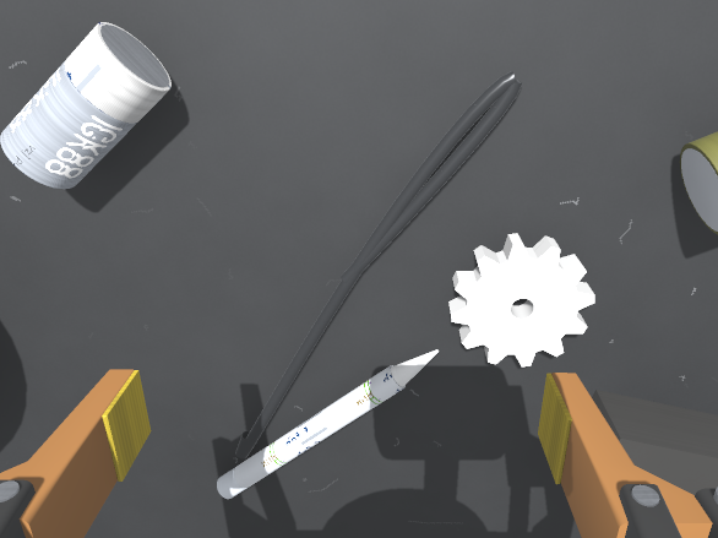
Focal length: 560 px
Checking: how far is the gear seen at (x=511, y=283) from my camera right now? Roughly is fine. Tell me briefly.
Around 21cm.

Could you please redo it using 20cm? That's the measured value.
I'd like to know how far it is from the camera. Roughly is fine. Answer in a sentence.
That's 20cm.

